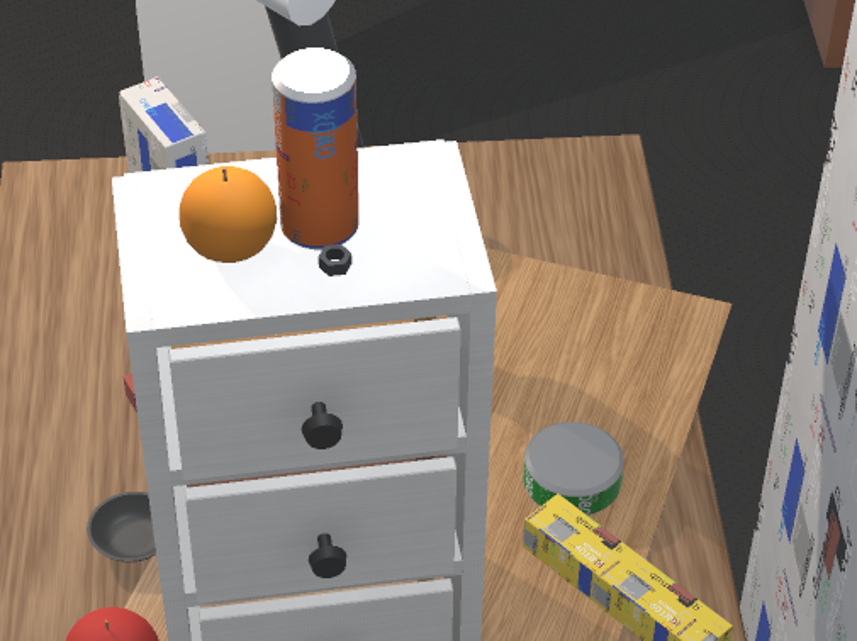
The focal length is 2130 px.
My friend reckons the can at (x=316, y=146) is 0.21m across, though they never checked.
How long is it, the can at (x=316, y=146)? It comes to about 0.14m.
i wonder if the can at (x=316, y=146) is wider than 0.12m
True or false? false
